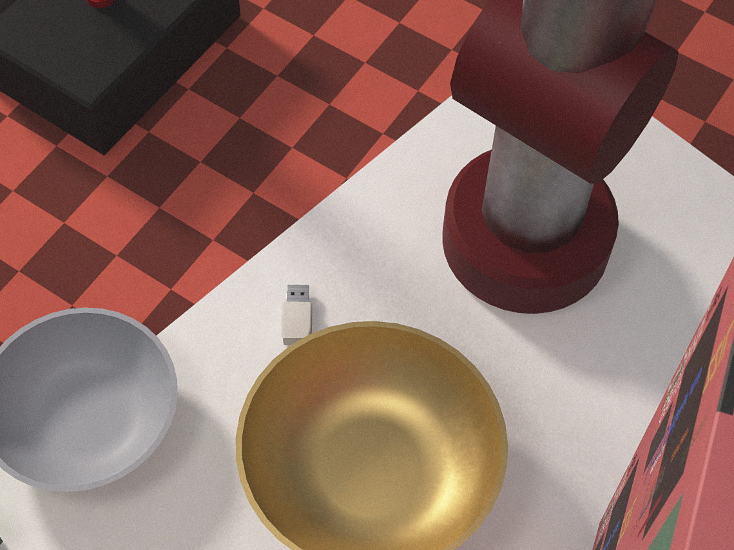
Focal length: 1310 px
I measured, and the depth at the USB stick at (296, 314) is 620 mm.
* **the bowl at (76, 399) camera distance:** 603 mm
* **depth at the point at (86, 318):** 605 mm
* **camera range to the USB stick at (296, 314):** 620 mm
